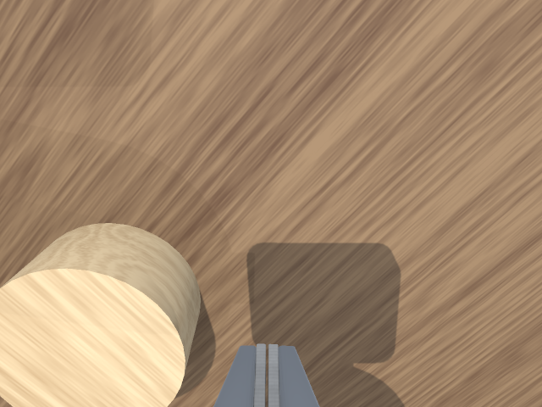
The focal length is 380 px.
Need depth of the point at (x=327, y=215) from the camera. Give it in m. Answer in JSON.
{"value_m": 0.126}
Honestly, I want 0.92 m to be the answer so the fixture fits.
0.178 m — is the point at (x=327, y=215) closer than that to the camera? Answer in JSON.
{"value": true}
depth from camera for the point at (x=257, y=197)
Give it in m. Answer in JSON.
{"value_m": 0.123}
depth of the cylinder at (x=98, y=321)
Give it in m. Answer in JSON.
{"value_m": 0.103}
